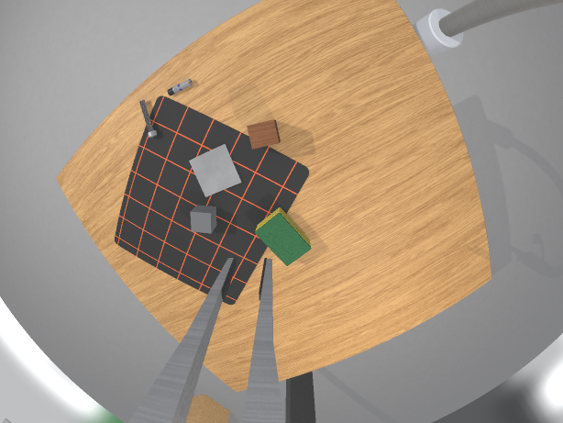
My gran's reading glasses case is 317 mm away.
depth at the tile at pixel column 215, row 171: 486 mm
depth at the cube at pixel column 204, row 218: 479 mm
